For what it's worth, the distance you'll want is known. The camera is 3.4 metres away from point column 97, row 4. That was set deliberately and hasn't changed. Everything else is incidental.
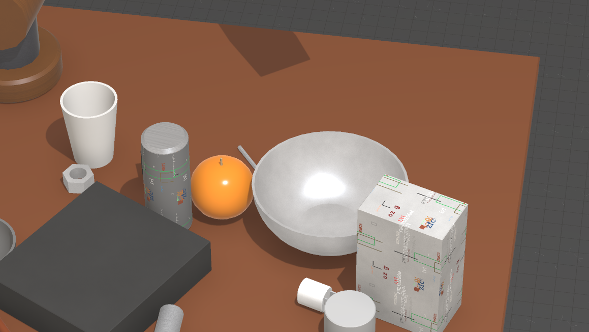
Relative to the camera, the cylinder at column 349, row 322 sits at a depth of 1.97 metres.
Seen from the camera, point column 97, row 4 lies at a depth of 3.4 metres.
